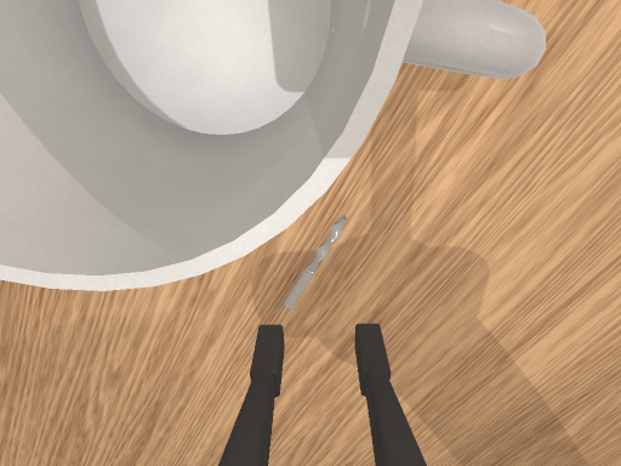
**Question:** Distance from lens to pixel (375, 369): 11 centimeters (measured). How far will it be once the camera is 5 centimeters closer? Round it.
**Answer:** 6 centimeters.

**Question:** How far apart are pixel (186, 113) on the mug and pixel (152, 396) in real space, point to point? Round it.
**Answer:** 20 centimeters.

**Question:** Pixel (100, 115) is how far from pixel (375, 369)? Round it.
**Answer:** 13 centimeters.

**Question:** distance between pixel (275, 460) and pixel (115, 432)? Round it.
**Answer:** 13 centimeters.

